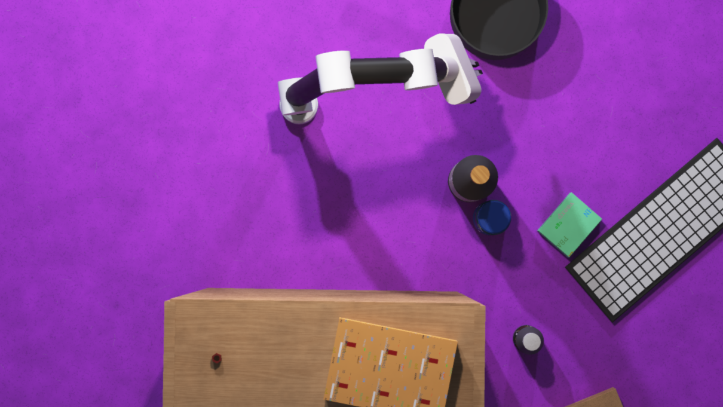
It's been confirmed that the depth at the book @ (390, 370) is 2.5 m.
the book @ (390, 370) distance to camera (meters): 2.5
